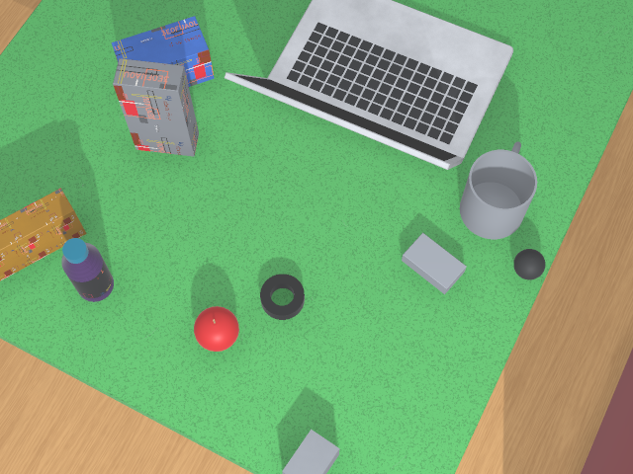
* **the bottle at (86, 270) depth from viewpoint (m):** 1.29
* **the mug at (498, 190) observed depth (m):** 1.44
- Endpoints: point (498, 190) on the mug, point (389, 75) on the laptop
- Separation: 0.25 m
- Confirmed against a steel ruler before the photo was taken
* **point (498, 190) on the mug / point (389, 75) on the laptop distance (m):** 0.25
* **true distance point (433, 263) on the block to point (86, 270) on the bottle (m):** 0.48
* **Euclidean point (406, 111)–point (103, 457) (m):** 1.05
